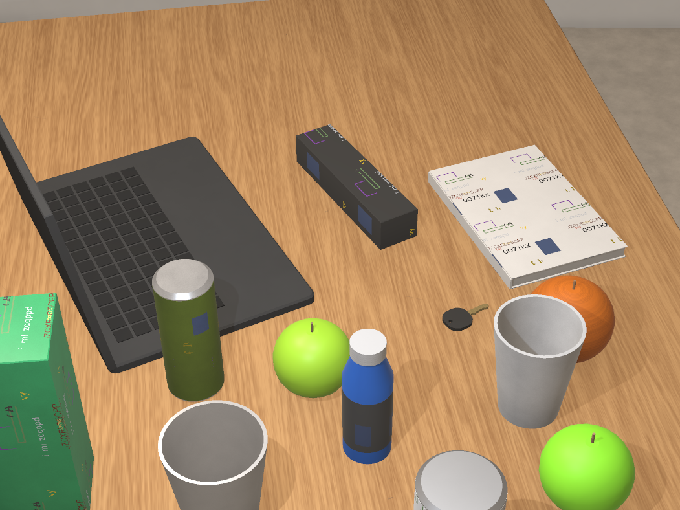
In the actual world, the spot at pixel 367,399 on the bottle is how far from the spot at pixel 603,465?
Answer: 19.2 cm.
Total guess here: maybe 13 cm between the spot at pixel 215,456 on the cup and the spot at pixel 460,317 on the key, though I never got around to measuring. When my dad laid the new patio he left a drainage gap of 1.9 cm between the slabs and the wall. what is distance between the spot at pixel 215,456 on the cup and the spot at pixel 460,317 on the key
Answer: 30.3 cm.
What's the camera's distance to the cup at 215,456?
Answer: 95 cm.
